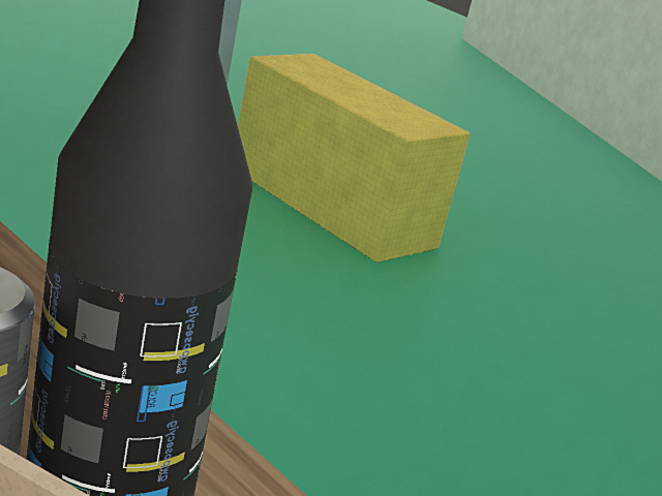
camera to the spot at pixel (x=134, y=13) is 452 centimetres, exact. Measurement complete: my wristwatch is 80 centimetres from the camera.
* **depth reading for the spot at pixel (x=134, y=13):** 452 centimetres.
